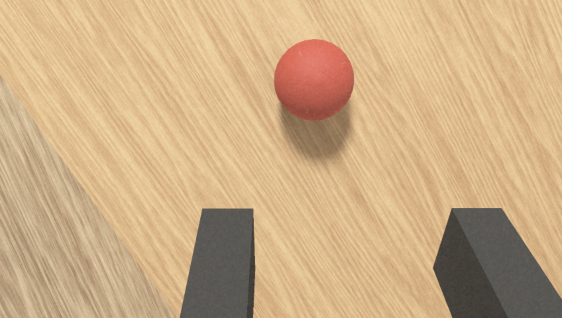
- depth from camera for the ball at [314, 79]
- 20.7 cm
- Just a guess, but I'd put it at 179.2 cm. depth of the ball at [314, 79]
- 20.7 cm
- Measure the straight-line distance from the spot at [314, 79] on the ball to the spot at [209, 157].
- 8.4 cm
